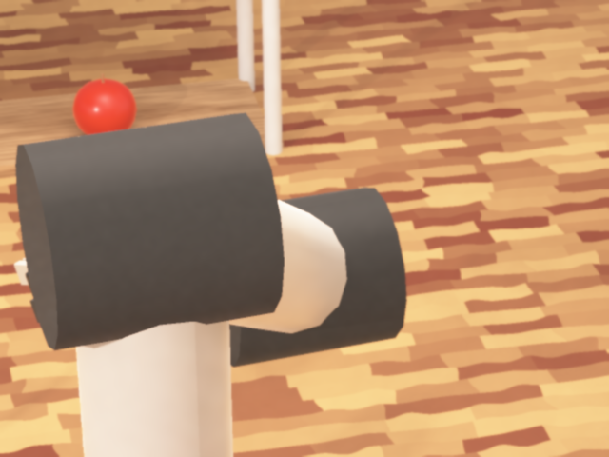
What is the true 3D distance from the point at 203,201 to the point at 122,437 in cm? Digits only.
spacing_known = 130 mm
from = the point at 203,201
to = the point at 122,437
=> 13
